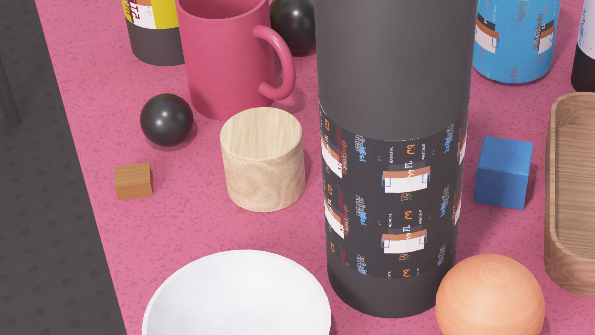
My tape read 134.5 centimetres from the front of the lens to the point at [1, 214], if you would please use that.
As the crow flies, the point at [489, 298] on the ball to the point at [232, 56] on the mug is 22.7 centimetres.
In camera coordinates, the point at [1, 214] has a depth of 134.5 centimetres.
